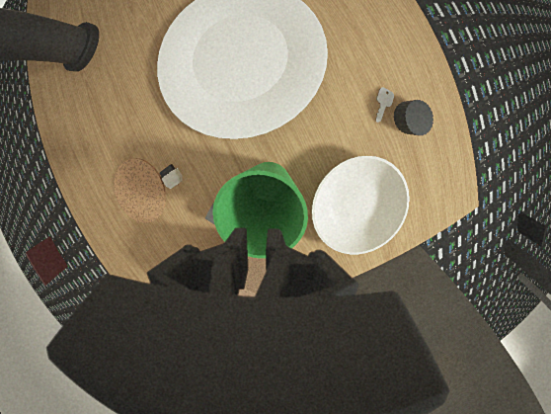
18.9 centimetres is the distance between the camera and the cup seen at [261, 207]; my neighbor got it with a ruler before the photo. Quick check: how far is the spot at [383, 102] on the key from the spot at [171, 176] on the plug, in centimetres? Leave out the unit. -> 20.8
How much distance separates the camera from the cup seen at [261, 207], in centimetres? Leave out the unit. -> 18.9
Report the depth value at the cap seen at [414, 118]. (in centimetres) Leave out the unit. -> 14.9
